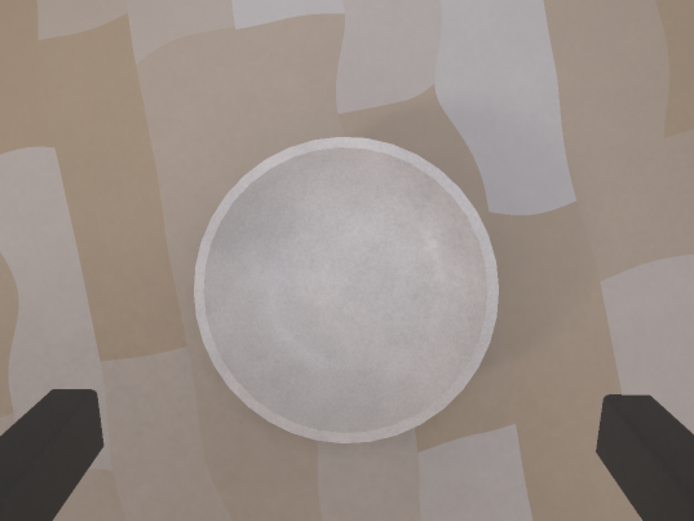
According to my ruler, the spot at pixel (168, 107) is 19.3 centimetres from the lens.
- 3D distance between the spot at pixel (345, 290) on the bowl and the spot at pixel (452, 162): 5.2 centimetres.
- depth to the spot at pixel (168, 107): 19.3 centimetres.
